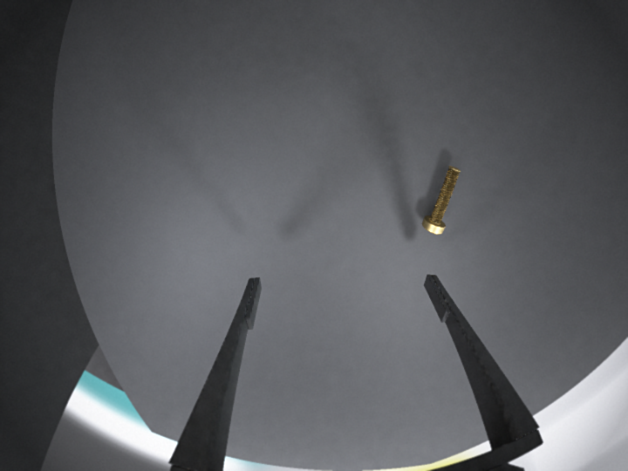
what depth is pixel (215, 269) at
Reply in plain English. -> Relative to the camera, pixel (215, 269) sits at a depth of 14.3 centimetres.
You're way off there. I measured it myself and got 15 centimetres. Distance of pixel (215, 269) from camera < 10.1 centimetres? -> No
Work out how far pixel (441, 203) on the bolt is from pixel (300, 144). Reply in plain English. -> The direct distance between pixel (441, 203) on the bolt and pixel (300, 144) works out to 7.2 centimetres.
